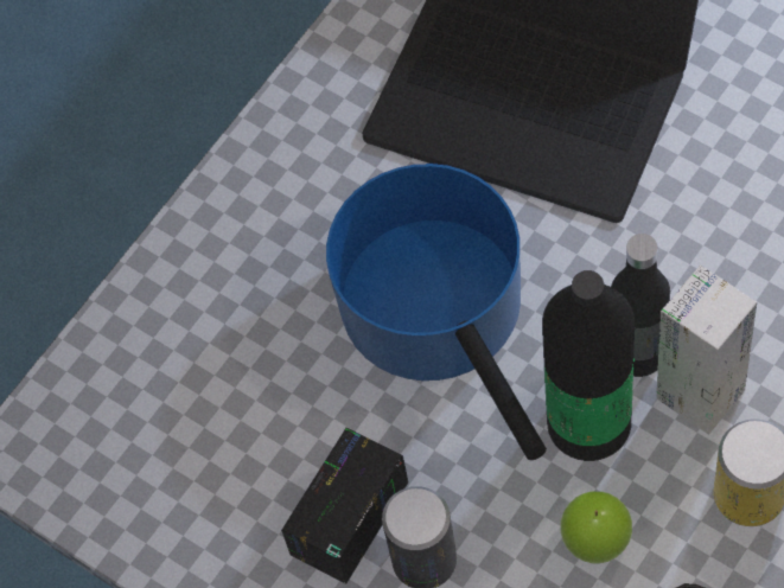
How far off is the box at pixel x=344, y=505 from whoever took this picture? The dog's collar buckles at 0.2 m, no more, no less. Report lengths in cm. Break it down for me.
True span ≈ 14.2 cm
Endpoints: (309, 564), (382, 444)
Apparent span = √((382 − 309)² + (564 − 444)²) = 140 px
Focal length ≈ 2260 px
Distance from the camera = focal length × true span / apparent span = 2260 × 14.2 / 140 = 229.2 cm
